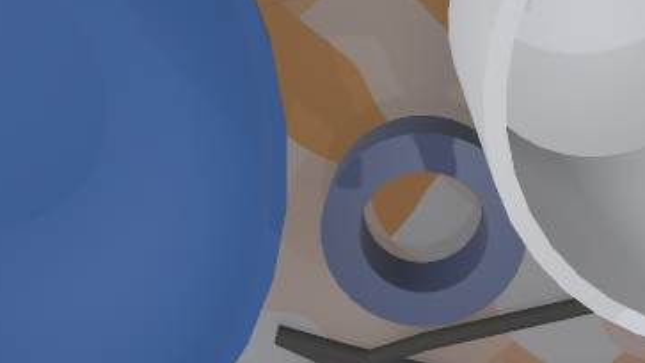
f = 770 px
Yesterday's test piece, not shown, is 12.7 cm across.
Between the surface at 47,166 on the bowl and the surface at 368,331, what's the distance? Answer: Roughly 9.7 cm
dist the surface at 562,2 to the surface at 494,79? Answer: Roughly 9.6 cm
